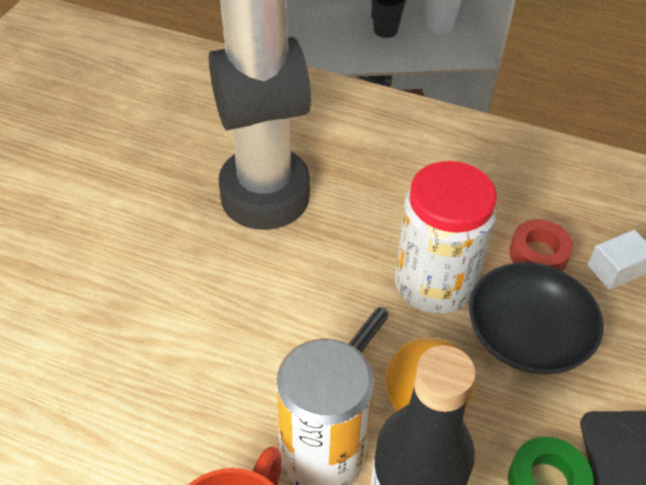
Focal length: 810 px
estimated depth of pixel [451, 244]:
25.5 inches.
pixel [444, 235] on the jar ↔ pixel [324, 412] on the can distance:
7.5 inches.
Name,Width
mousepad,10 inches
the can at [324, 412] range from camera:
20.8 inches.
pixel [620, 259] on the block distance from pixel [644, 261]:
0.9 inches.
